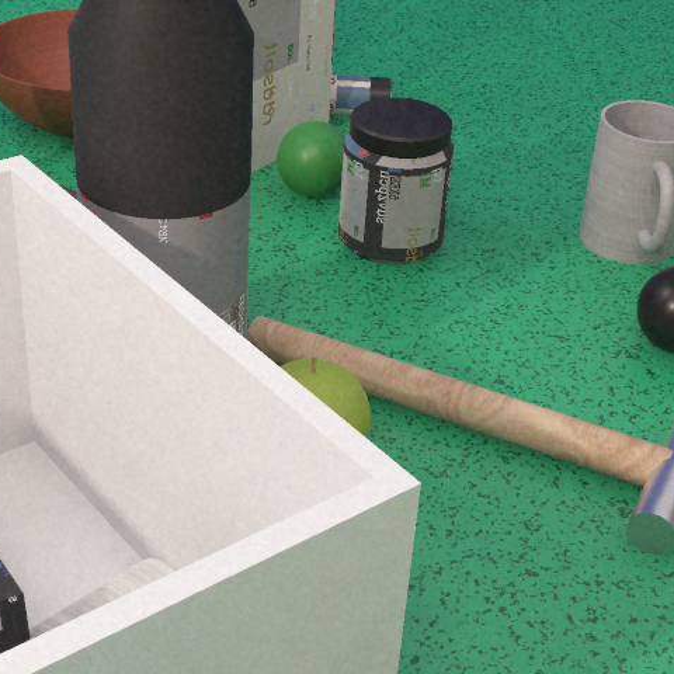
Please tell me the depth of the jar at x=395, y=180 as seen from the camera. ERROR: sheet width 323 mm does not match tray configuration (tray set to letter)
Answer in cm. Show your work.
True size ≈ 7.3 cm
Edges: (341, 176), (449, 185)
Size in pixels = sqrt((449 - 341)^2 + (185 - 176)^2) = 108 px
Focal length ≈ 1320 px
Depth = focal length * true size / size in pixels = 1320 * 7.3 / 108 = 89.2 cm
